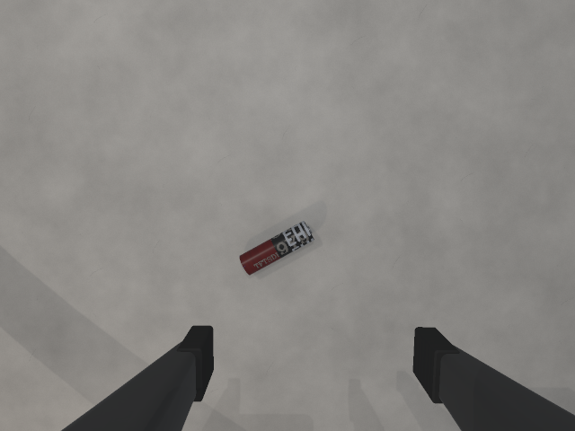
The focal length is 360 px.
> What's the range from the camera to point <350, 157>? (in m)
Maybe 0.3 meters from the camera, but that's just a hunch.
About 0.343 meters
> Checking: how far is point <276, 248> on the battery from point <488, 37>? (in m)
About 0.278 meters
